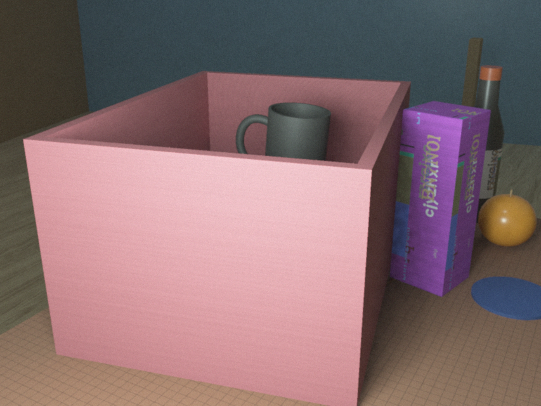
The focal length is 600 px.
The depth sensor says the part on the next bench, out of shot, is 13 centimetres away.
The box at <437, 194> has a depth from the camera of 66.8 centimetres.
